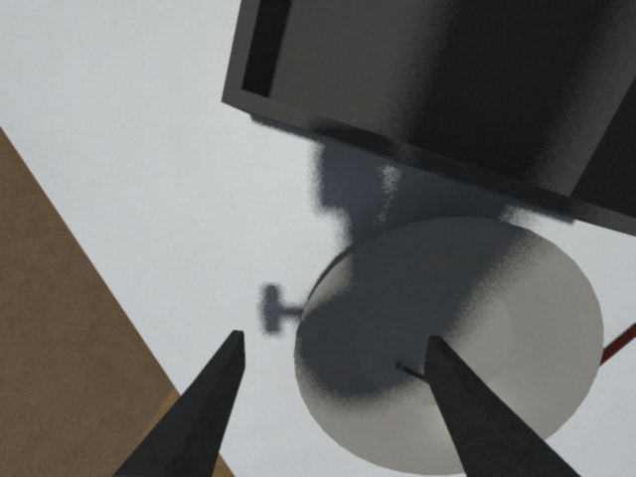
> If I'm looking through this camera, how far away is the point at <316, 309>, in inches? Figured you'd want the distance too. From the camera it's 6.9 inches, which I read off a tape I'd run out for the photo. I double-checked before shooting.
6.9 inches
